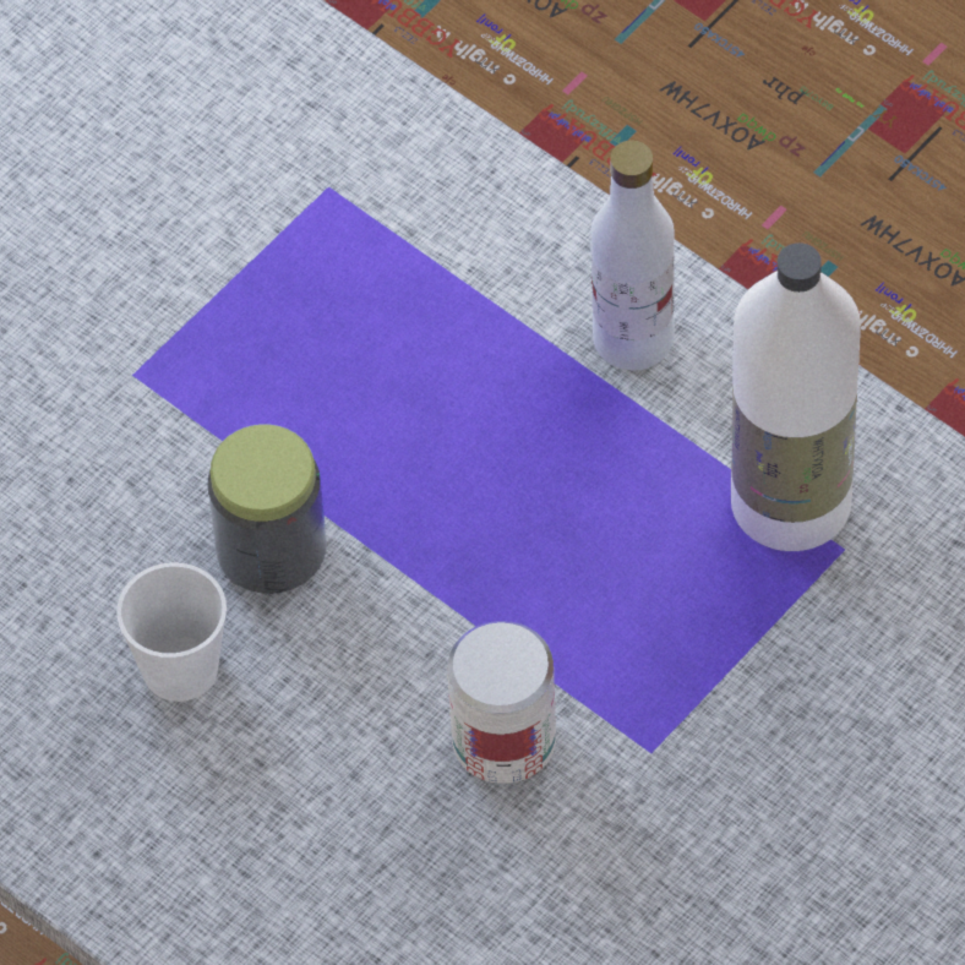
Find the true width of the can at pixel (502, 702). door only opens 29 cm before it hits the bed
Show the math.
Distance from the camera ≈ 402.3 cm
Endpoints: (449, 704), (553, 700)
Apparent size = √((553 − 449)² + (704 − 700)²) = 104 px
Focal length ≈ 5800 px
Actual size = distance from the camera × apparent size ÷ focal length = 402.3 × 104 ÷ 5800 = 7.2 cm
